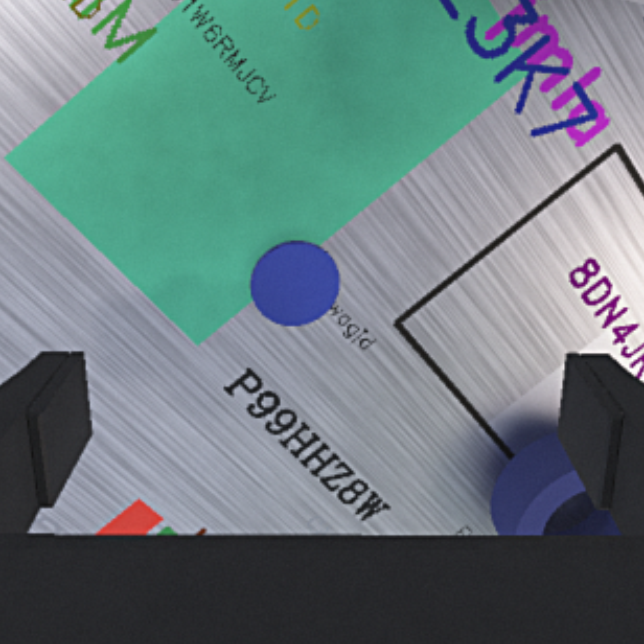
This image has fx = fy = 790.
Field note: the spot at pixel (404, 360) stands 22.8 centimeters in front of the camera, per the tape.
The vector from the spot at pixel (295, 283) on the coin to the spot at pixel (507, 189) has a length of 6.2 centimeters.
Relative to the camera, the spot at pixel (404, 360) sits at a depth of 22.8 centimeters.
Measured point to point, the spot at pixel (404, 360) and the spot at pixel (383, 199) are 4.9 centimeters apart.
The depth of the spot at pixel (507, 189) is 21.2 centimeters.
